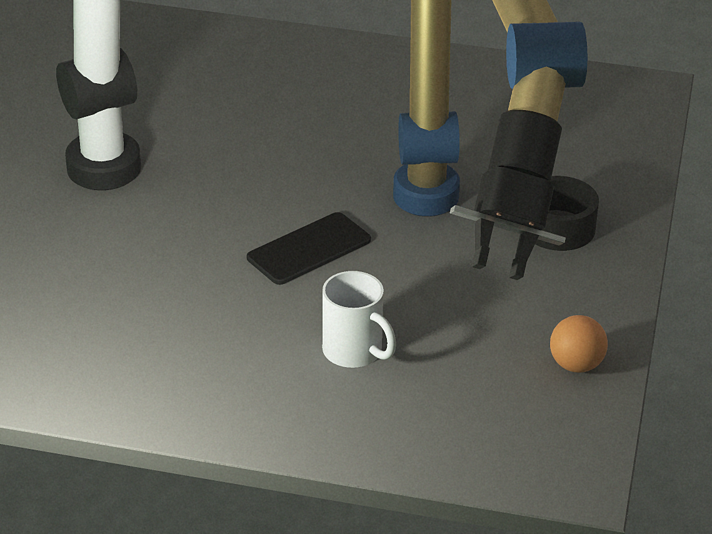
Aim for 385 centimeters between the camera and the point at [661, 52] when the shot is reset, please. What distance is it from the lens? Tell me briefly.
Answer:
The scene depth at the point at [661, 52] is 448 centimeters.
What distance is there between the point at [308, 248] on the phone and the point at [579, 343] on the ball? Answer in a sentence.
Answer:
The Euclidean distance from the point at [308, 248] on the phone to the point at [579, 343] on the ball measures 39 centimeters.
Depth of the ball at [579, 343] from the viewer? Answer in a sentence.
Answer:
The distance between the lens and the ball at [579, 343] is 214 centimeters.
